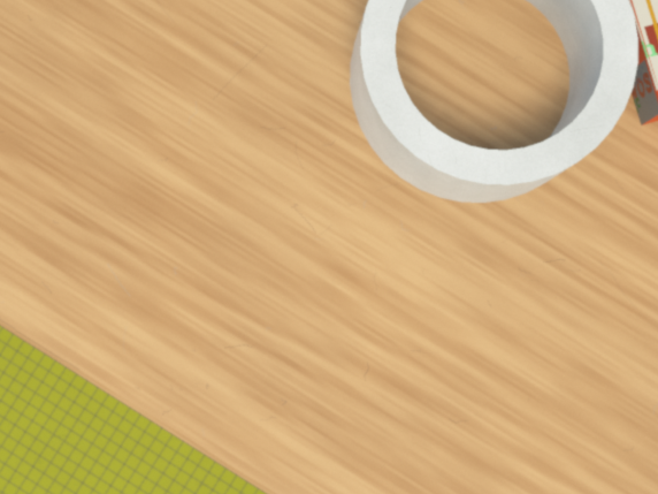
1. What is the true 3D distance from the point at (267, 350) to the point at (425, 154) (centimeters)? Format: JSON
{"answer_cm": 10.2}
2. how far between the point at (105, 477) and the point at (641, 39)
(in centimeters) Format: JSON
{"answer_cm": 80.8}
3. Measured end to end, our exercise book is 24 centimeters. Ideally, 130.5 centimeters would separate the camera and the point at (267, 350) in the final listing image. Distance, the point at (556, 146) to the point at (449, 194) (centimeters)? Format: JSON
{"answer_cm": 5}
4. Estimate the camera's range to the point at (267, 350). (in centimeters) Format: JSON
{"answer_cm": 49.6}
